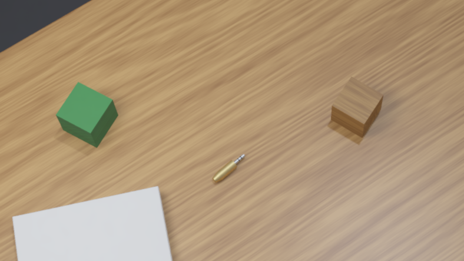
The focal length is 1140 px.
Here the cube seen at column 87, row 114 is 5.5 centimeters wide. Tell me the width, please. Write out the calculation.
True size ≈ 5.5 cm (as stated)
So the width is 5.5 cm.
